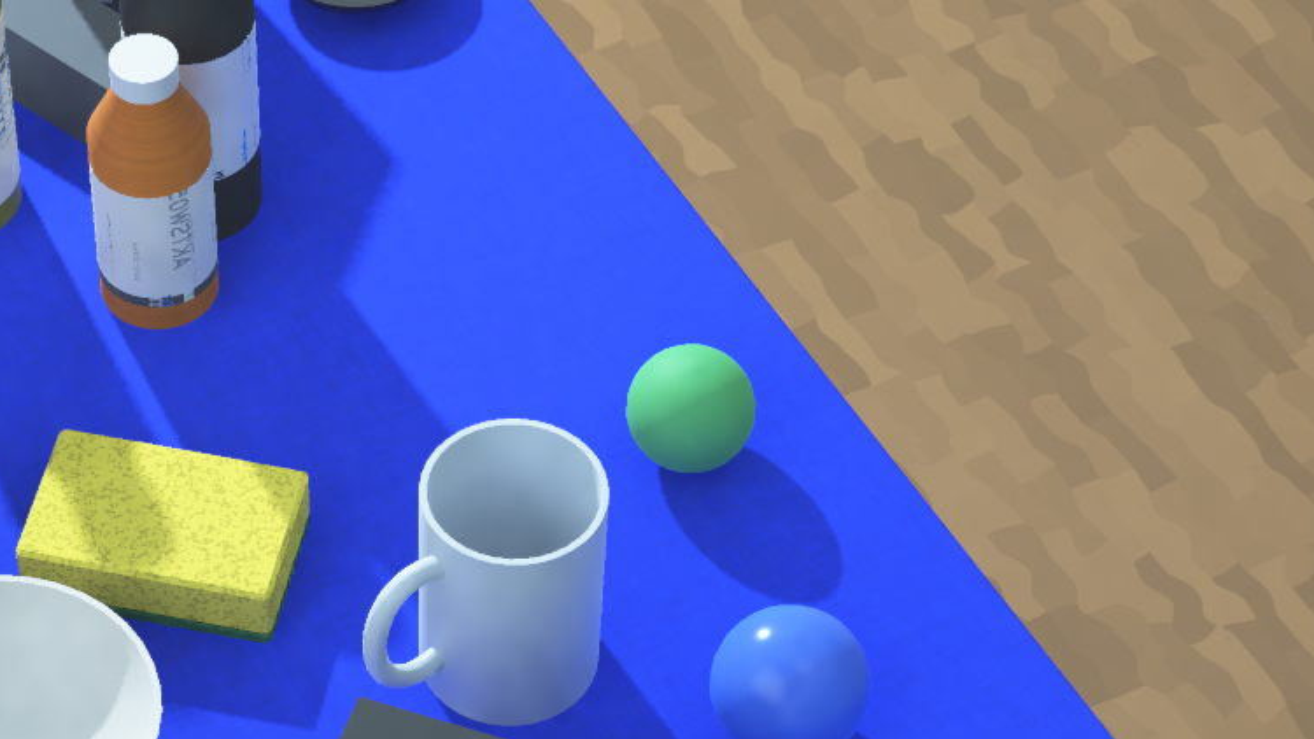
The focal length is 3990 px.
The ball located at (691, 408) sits 172 cm from the camera.
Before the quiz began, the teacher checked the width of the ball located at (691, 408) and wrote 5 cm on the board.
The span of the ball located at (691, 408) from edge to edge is 5 cm.
